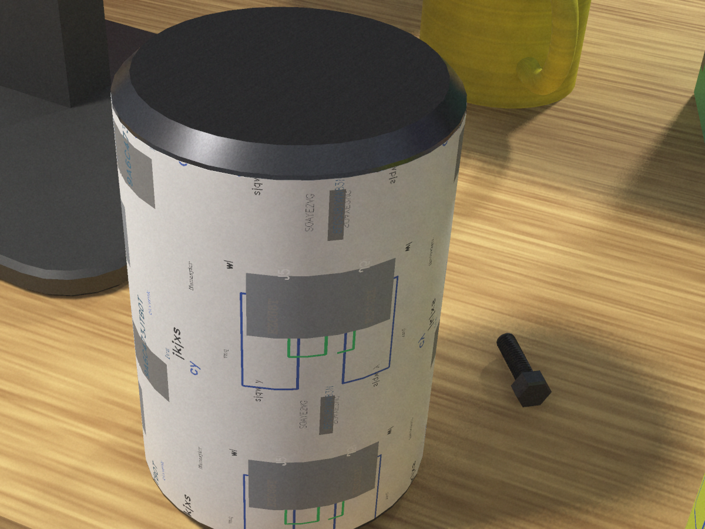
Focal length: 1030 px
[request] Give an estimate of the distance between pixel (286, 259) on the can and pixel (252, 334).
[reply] roughly 20 mm
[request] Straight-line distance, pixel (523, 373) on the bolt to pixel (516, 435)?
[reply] roughly 18 mm
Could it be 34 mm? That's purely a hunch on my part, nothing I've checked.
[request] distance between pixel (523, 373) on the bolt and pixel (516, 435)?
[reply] roughly 18 mm
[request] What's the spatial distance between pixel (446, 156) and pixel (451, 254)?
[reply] roughly 152 mm
